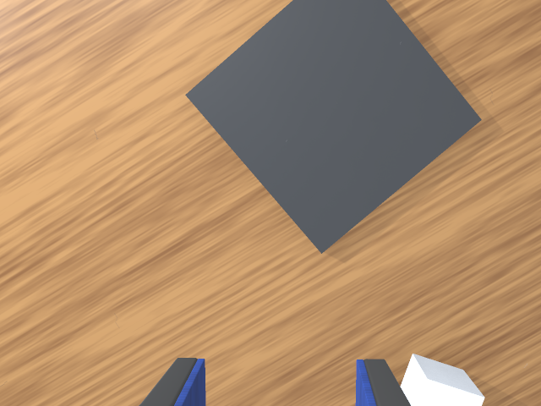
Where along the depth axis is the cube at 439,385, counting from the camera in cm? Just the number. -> 22.1
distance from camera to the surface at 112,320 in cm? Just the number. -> 26
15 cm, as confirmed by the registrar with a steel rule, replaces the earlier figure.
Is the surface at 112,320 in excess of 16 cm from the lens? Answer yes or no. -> No
